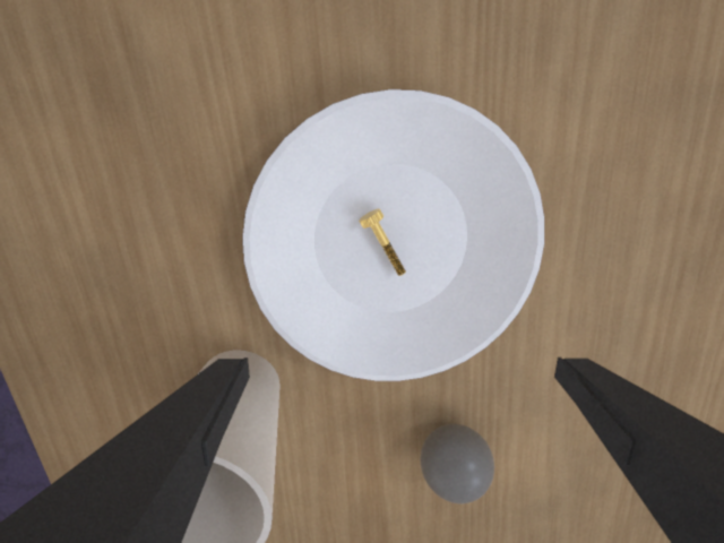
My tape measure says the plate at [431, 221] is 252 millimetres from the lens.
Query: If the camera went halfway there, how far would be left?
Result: 126 millimetres
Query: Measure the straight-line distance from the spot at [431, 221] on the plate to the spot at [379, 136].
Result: 61 millimetres
